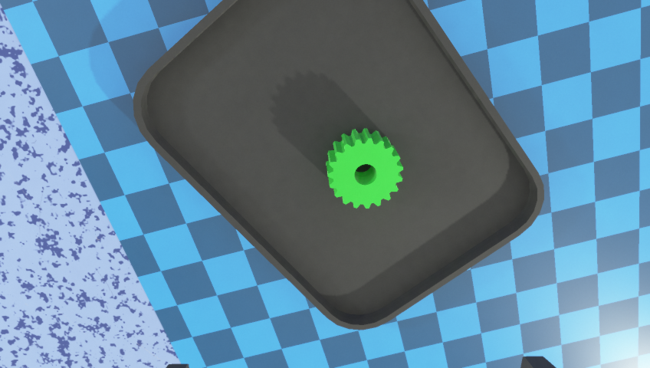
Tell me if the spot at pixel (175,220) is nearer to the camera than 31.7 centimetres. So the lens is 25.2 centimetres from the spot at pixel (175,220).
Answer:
Yes.
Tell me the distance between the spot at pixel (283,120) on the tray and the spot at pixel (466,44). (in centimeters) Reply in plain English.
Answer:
Straight line: 9.5 centimetres.
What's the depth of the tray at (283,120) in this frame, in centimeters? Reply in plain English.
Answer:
The depth is 23 centimetres.
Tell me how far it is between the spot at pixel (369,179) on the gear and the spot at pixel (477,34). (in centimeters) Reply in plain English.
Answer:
It comes to 8.5 centimetres.
